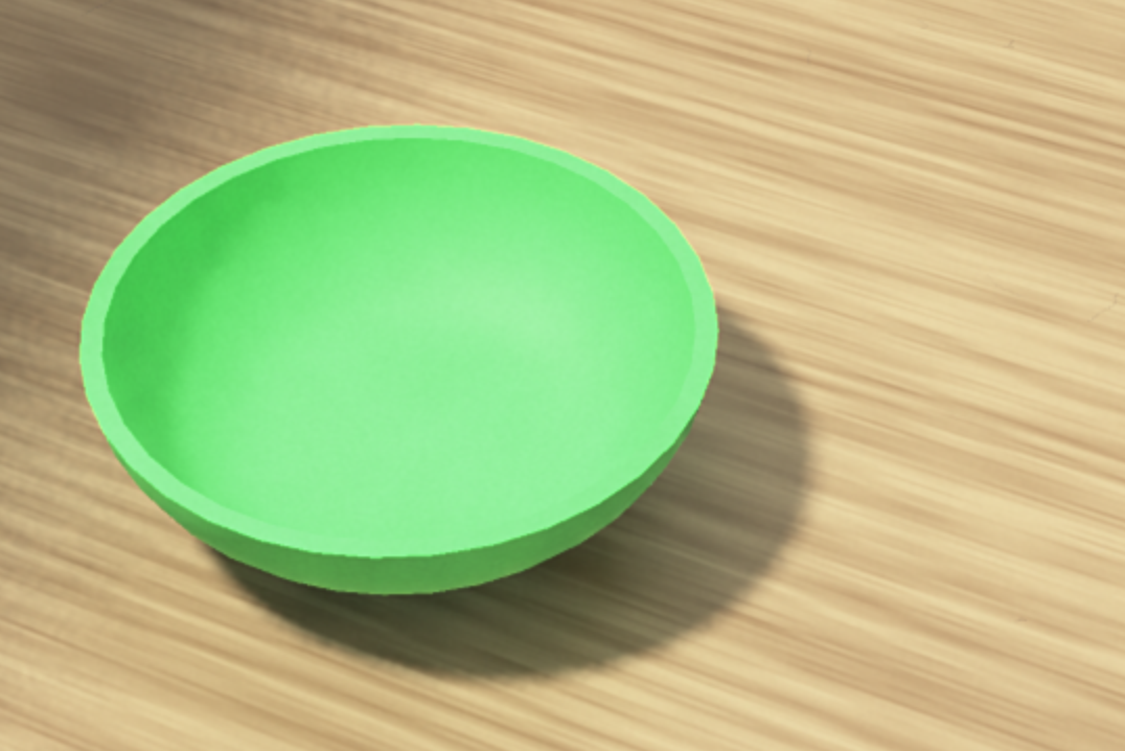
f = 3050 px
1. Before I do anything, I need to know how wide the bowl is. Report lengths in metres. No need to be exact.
0.09 m
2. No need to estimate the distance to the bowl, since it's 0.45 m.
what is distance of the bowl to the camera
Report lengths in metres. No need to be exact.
0.45 m
